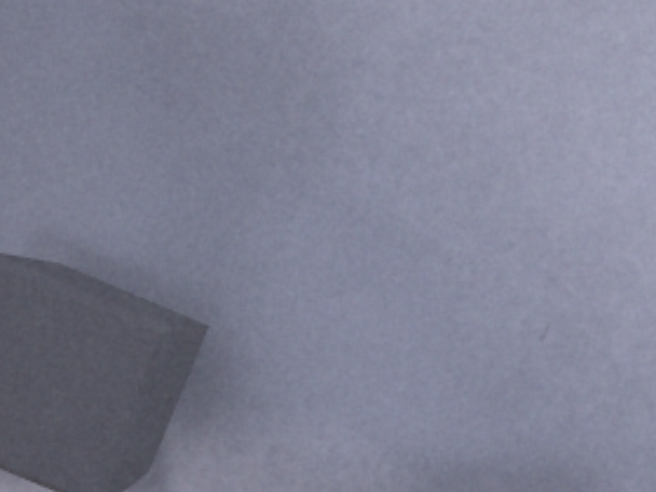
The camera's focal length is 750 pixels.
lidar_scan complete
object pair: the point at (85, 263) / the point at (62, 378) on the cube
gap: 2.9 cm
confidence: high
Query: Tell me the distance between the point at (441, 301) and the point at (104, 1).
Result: 6.7 cm
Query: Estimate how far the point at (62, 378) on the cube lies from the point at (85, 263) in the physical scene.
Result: 2.9 cm
